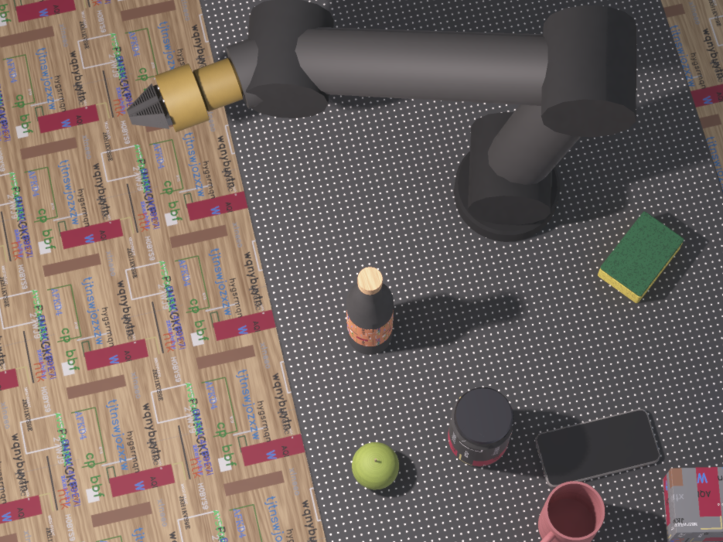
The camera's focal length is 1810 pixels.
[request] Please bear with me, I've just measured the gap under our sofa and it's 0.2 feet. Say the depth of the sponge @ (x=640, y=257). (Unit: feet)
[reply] about 7.9 feet
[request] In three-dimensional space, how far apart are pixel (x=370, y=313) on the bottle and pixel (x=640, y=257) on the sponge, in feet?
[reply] about 1.3 feet
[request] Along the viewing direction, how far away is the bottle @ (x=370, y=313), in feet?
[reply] about 7.4 feet
